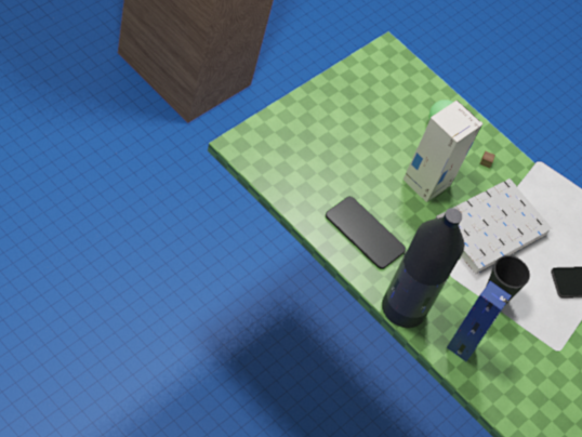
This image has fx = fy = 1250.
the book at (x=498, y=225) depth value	2.46 meters.
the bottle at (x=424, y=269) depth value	2.15 meters.
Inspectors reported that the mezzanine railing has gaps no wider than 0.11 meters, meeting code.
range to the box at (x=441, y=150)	2.37 meters.
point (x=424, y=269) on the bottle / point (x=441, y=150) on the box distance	0.31 meters.
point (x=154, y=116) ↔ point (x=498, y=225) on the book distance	1.41 meters.
